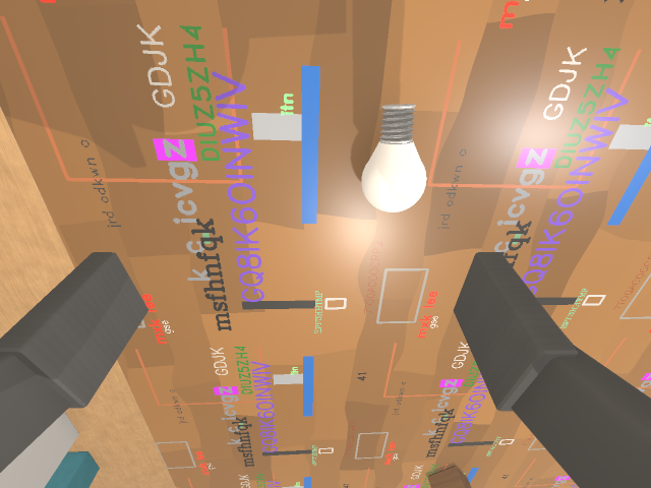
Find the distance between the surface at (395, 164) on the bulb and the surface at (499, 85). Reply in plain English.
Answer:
About 6.3 cm, straight-line.
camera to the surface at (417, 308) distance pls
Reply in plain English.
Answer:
I'd estimate 18.7 cm.
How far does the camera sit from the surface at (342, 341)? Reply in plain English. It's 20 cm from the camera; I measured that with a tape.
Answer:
You said it's 20 cm.
